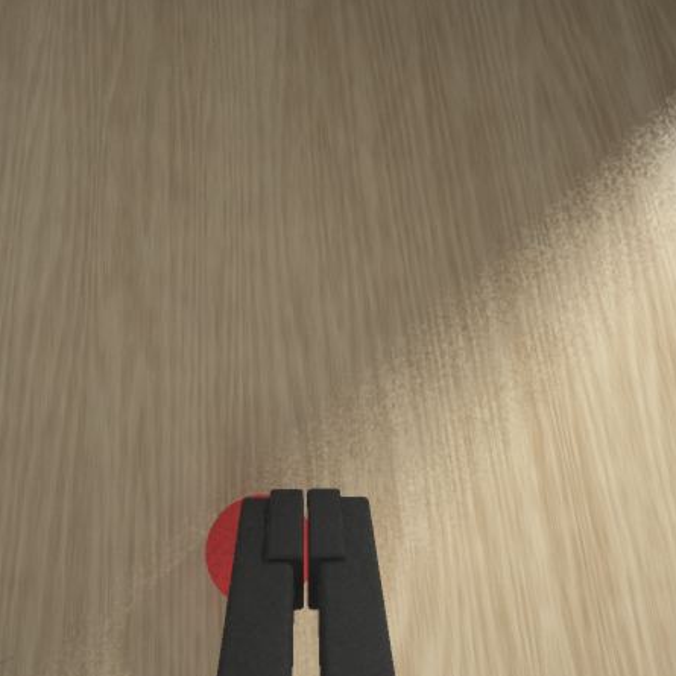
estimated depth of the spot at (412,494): 26.6cm
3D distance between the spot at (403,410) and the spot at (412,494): 3.6cm
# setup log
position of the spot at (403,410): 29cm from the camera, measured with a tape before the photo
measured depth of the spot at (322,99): 35.3cm
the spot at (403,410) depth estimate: 29cm
